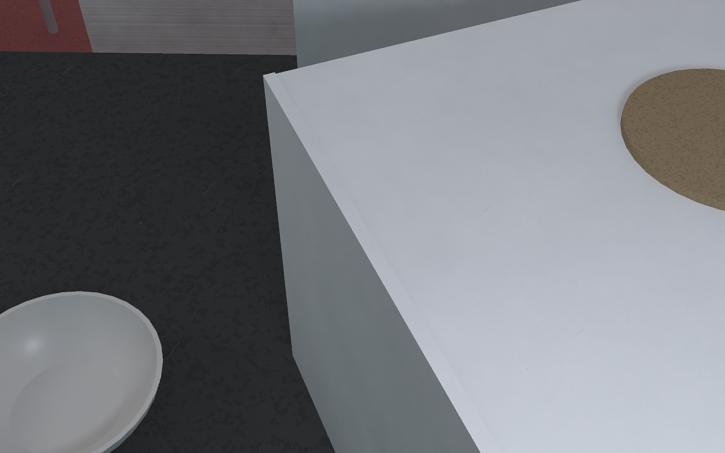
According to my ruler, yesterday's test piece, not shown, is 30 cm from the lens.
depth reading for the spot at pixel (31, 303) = 50 cm.
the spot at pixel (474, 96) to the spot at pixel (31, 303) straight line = 31 cm.
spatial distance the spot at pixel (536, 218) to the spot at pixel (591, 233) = 2 cm.
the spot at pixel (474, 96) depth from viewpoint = 35 cm.
